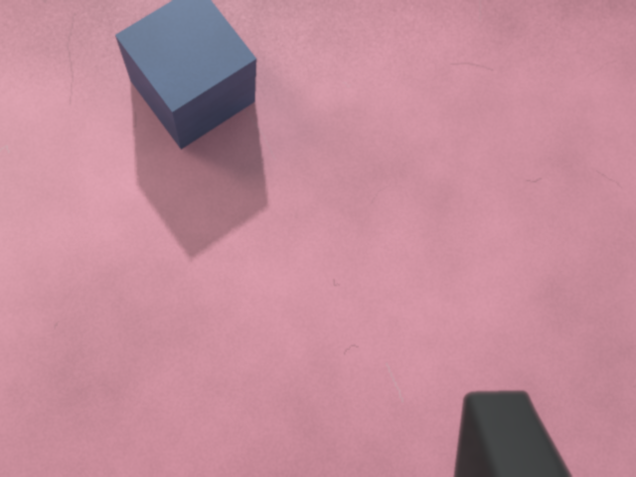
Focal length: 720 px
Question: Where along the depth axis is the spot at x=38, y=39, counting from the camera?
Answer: Around 23 cm

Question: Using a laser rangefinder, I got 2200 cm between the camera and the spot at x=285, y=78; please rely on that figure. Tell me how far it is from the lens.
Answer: I think there's been a mix-up: it looks like 23.5 cm, not 2200 cm.

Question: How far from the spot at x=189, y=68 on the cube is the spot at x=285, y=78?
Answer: Around 4.2 cm

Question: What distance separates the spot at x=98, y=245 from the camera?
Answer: Around 21.5 cm

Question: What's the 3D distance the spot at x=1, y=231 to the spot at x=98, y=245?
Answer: Around 2.9 cm

